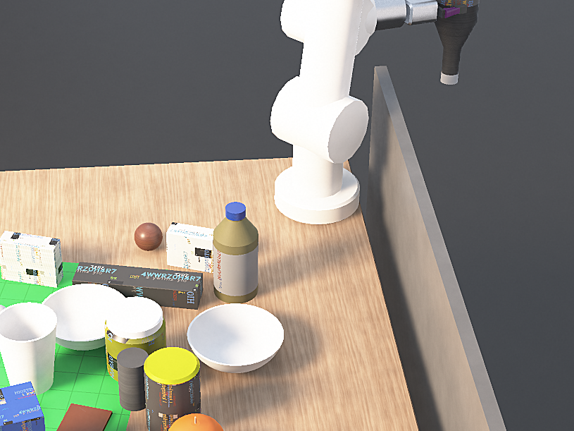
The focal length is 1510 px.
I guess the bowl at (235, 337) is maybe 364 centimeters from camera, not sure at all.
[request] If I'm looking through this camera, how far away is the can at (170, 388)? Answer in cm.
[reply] 196 centimeters
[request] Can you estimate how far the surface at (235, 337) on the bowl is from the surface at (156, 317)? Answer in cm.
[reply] 16 centimeters
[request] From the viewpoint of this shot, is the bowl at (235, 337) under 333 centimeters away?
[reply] yes
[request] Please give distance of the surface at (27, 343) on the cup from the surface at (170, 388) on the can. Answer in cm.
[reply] 21 centimeters
